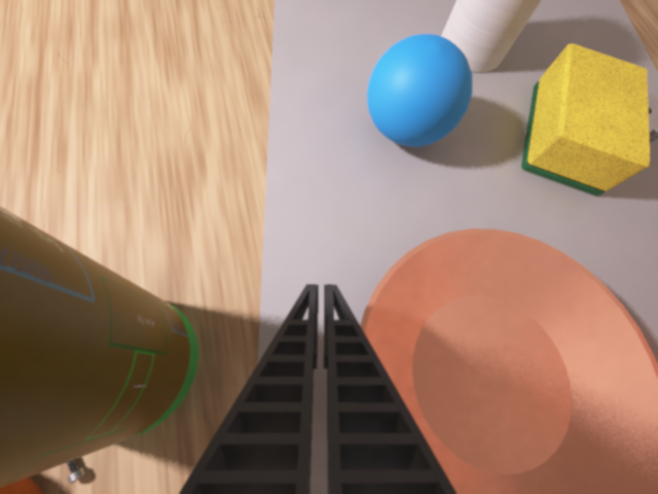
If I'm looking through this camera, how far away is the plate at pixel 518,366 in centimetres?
Relative to the camera, the plate at pixel 518,366 sits at a depth of 17.6 cm.
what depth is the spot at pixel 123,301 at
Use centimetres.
The range from the camera to the spot at pixel 123,301 is 10 cm.
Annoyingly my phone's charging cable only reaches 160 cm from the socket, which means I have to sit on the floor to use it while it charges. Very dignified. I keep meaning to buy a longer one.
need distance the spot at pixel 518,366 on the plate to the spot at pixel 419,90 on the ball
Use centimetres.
The direct distance between the spot at pixel 518,366 on the plate and the spot at pixel 419,90 on the ball works out to 15.7 cm.
